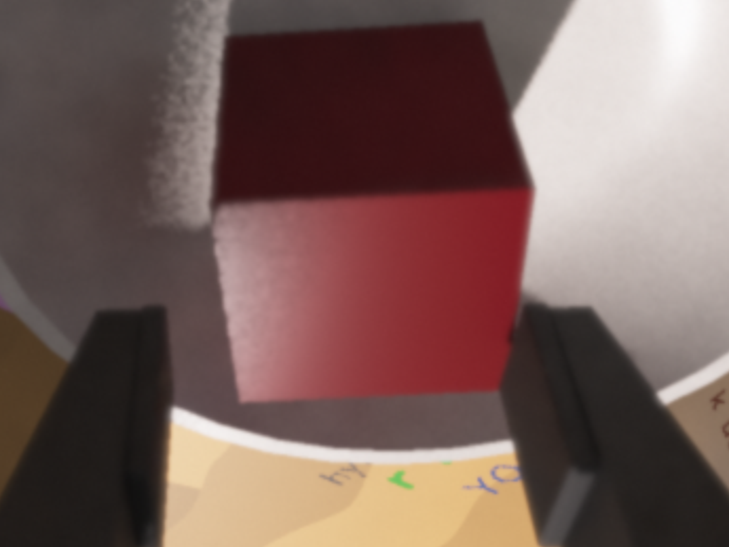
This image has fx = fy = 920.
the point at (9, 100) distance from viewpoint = 97 millimeters.
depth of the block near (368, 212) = 88 millimeters.
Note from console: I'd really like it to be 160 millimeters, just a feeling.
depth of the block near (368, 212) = 88 millimeters.
